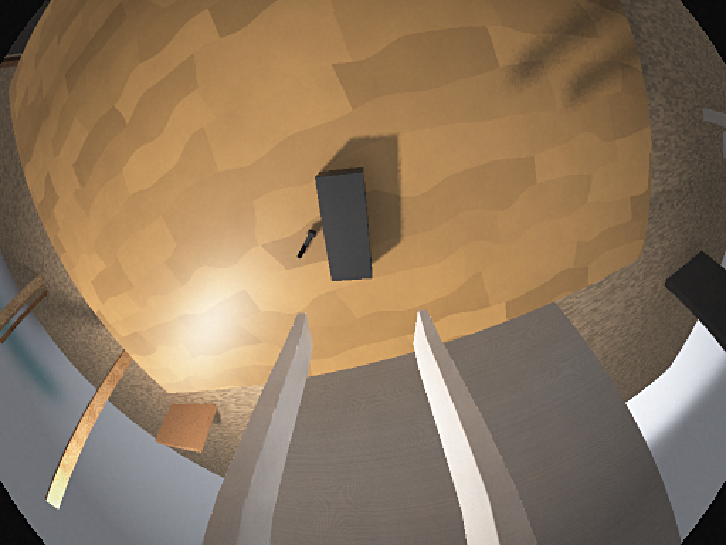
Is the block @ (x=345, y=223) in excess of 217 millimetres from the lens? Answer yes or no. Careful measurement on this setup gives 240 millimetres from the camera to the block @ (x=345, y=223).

yes

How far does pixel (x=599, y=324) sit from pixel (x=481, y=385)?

about 1770 millimetres

